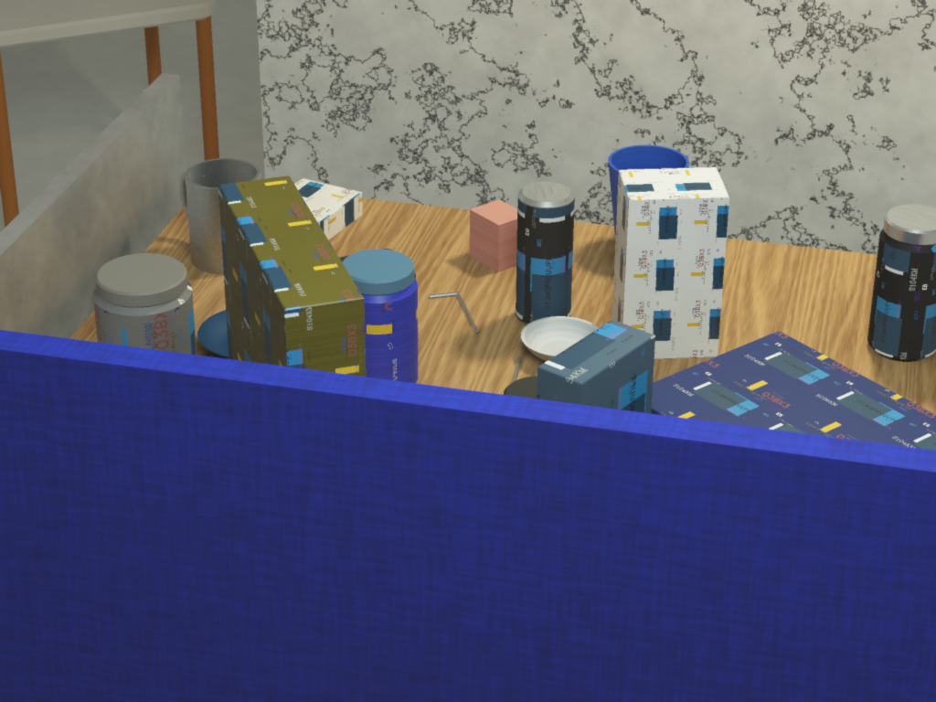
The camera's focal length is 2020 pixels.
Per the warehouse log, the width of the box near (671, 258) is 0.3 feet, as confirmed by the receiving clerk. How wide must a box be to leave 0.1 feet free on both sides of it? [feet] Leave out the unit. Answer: 0.5
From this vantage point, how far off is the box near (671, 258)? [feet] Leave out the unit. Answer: 5.5
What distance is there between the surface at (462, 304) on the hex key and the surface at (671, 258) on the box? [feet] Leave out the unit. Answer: 0.7
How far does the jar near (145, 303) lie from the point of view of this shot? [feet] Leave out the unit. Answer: 5.3
